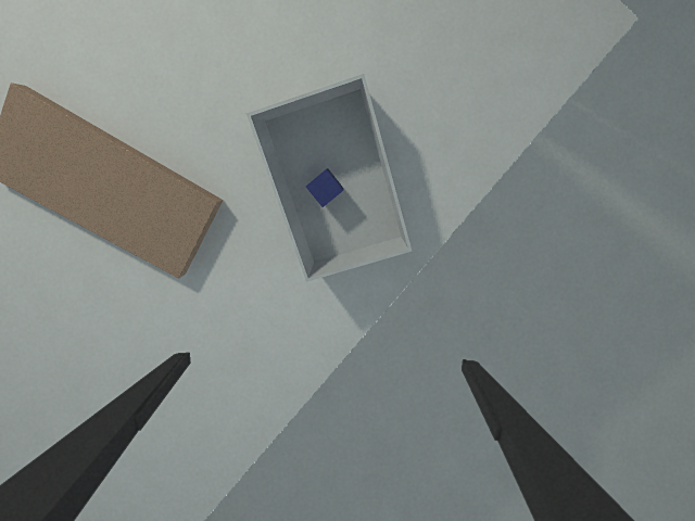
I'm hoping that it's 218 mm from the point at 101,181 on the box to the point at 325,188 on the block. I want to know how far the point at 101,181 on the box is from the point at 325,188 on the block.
266 mm
